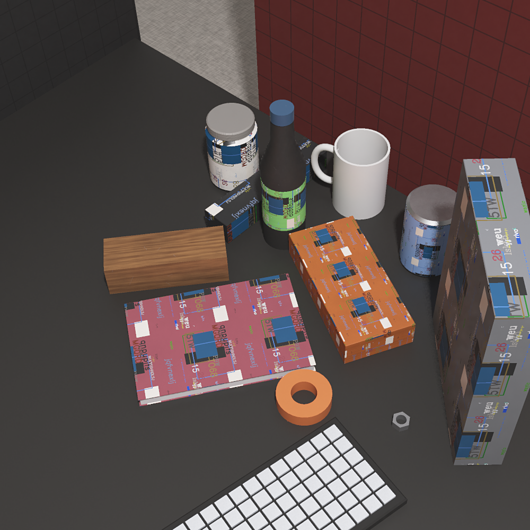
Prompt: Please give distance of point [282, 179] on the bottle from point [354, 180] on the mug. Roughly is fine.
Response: roughly 0.13 m

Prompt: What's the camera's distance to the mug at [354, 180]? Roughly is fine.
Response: roughly 1.22 m

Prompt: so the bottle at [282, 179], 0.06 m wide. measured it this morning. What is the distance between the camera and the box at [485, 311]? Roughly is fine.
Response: roughly 0.89 m

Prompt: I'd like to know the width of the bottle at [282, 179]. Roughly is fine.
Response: 0.06 m

